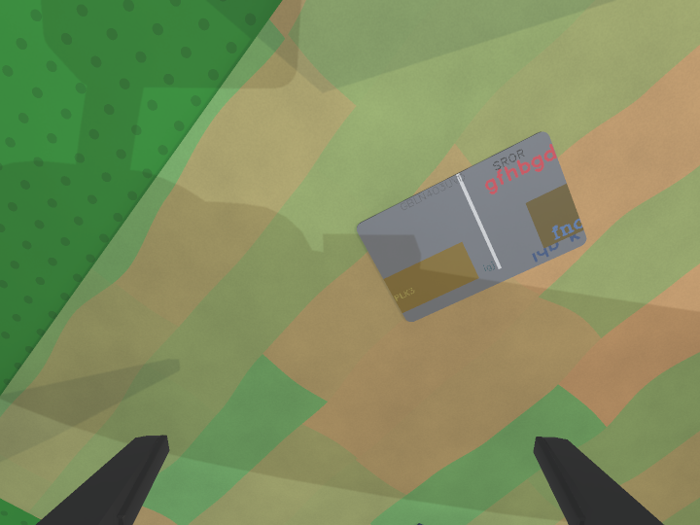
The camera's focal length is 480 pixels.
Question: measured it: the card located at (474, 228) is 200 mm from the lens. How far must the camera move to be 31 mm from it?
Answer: 169 mm

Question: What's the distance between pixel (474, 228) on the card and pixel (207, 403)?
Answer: Approximately 153 mm

